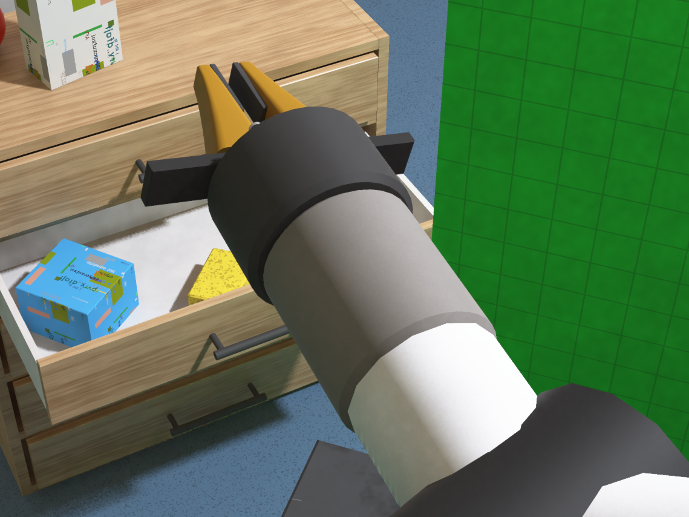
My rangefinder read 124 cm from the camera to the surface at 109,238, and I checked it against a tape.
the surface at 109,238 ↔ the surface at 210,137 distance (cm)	89.4
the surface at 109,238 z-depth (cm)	124
